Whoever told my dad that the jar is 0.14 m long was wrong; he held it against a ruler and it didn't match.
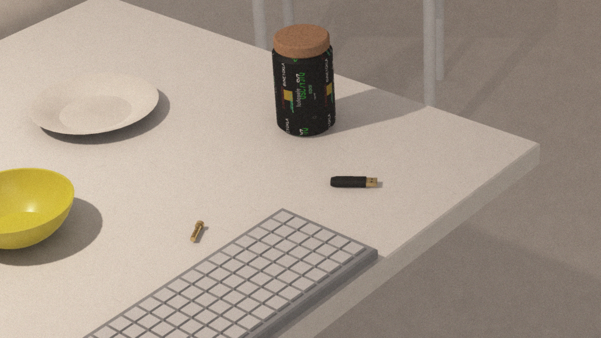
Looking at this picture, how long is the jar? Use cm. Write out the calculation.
Distance: about 157.2 cm
Opposite edges: (300, 24), (306, 136)
Apparent span = sqrt((306 - 300)^2 + (136 - 24)^2) = 112 px
Focal length: about 1350 px
Physical span = distance * apparent span / focal length = 157.2 * 112 / 1350 = 13.0 cm
